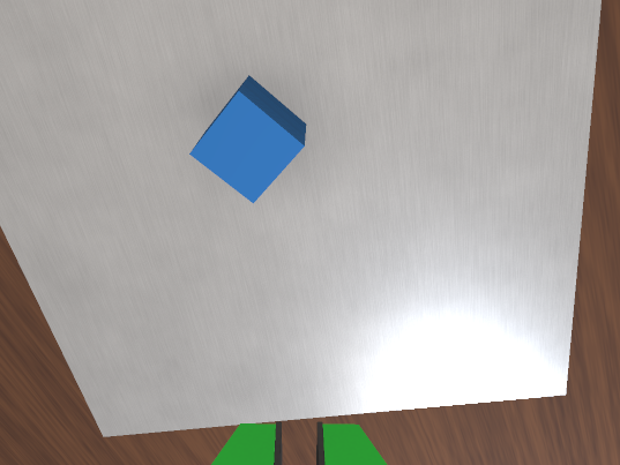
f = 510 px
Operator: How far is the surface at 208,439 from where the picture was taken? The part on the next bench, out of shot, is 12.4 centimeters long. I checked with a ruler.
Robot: 39.6 centimeters
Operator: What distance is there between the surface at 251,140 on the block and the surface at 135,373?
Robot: 21.3 centimeters
